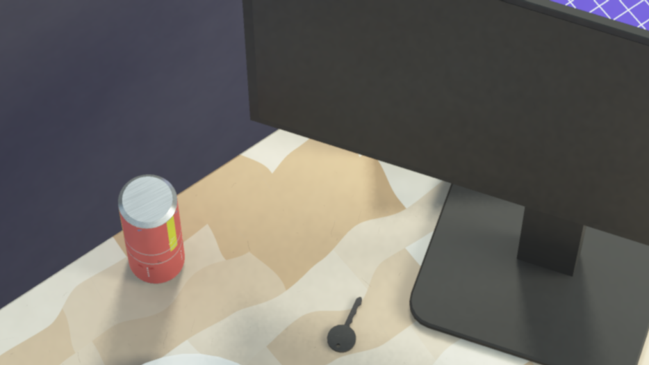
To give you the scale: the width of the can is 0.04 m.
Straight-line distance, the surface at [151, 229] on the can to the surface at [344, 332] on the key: 0.17 m.
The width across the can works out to 0.04 m.
